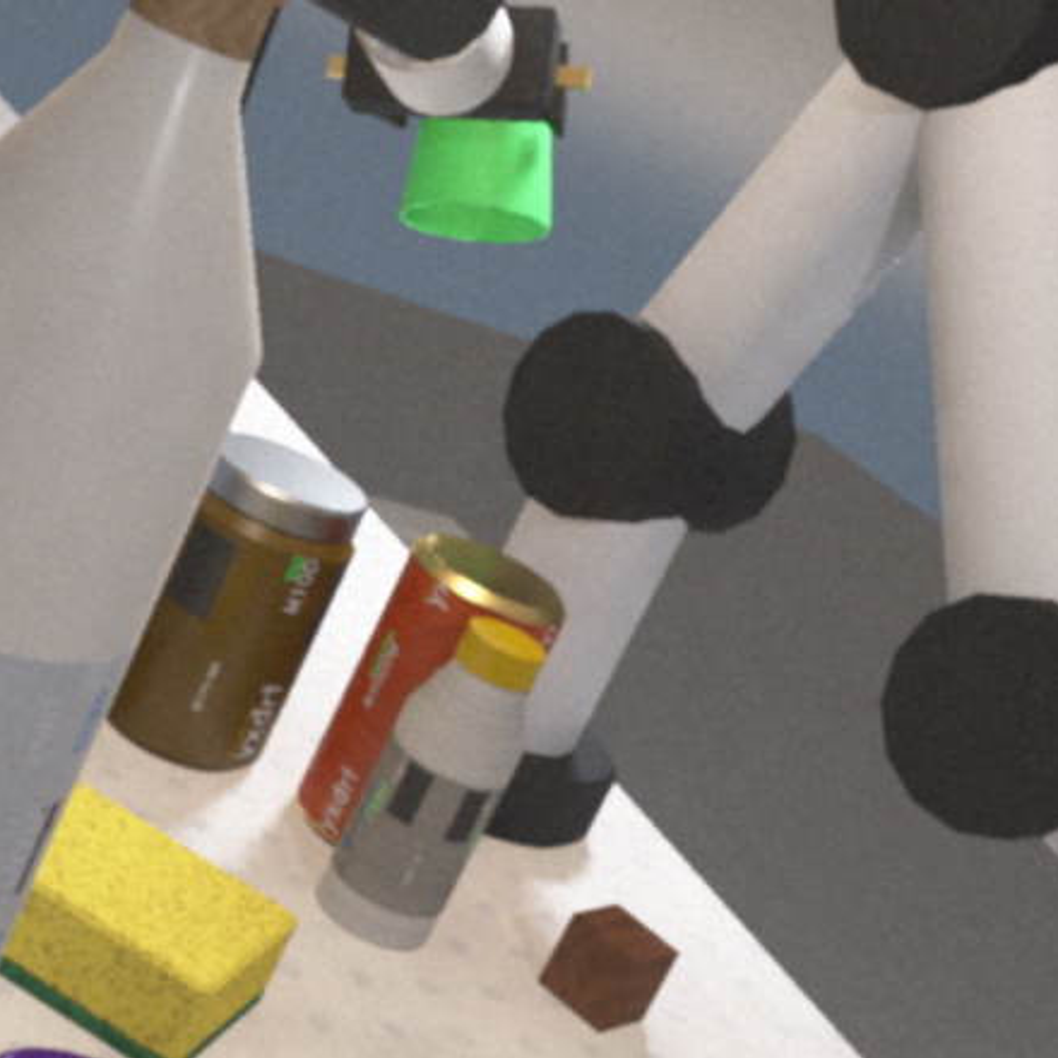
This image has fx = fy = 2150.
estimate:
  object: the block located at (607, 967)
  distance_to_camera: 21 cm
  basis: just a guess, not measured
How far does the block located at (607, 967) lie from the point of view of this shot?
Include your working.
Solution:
Actual size: about 4.2 cm
Edge pixels: (563, 933), (650, 1001)
Apparent size = sqrt((650 - 563)^2 + (1001 - 933)^2) = 110 px
Depth = focal length * actual size / apparent size = 2150 * 4.2 / 110 = 82.1 cm
